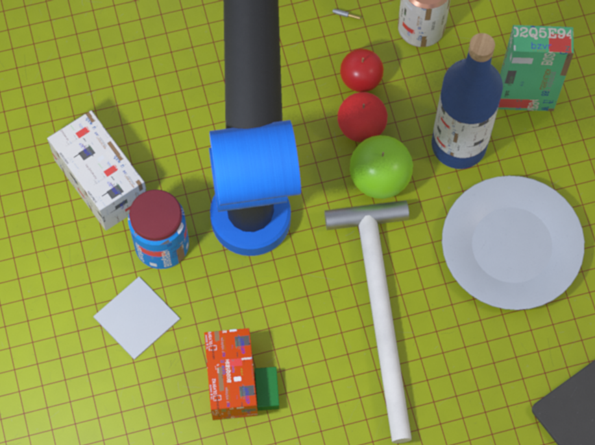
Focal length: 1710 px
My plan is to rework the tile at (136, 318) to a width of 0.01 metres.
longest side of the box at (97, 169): 0.14 metres
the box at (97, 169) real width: 0.08 metres
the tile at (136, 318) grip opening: 0.08 metres
